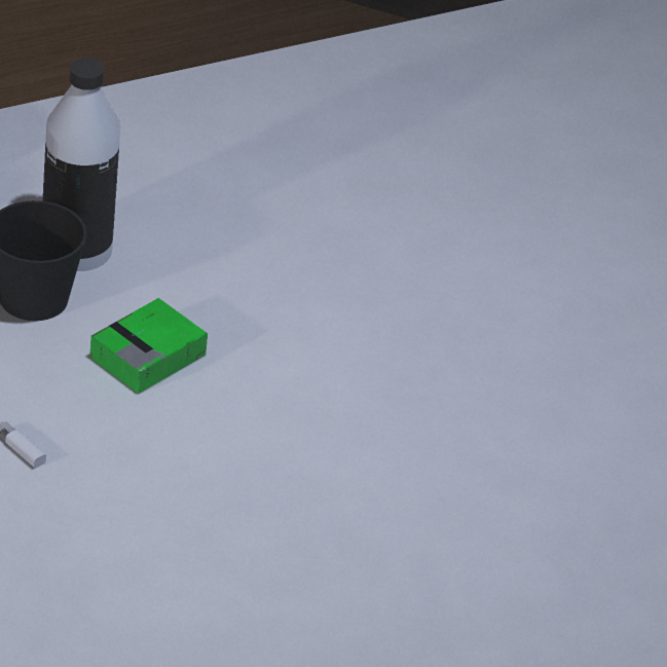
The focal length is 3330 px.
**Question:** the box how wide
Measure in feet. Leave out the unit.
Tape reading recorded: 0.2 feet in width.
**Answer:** 0.2

